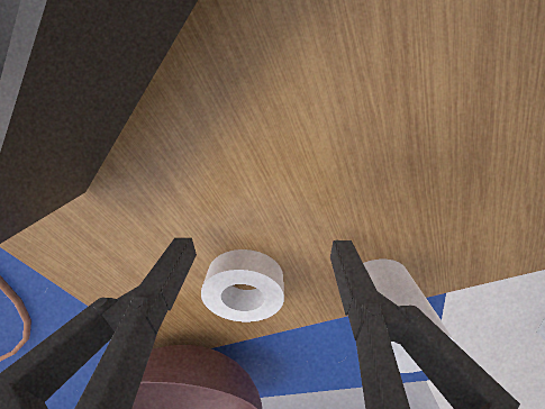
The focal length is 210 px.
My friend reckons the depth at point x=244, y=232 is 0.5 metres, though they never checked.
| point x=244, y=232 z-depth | 0.15 metres. |
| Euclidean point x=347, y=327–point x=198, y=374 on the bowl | 0.14 metres. |
